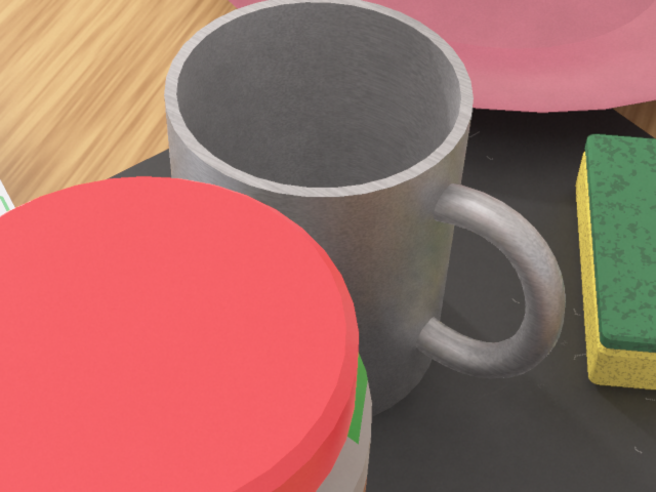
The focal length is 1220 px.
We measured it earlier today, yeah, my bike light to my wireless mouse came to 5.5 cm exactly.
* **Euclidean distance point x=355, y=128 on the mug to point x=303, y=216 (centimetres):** 8
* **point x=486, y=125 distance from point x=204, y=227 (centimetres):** 26
